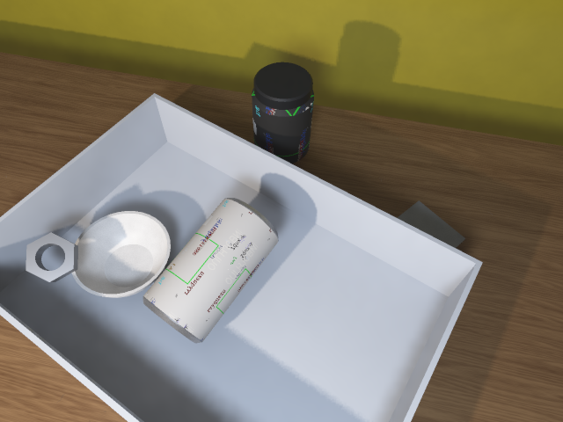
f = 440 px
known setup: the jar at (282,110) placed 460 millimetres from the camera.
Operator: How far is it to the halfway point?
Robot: 230 millimetres
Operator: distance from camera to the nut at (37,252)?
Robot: 391 millimetres
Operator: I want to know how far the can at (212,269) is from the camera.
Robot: 370 millimetres
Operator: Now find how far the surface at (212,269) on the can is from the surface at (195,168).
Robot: 190 millimetres
